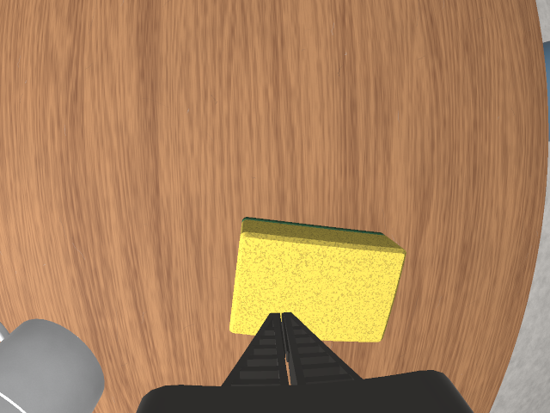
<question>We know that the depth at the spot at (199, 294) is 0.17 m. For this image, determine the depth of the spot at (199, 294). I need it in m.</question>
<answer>0.17 m</answer>
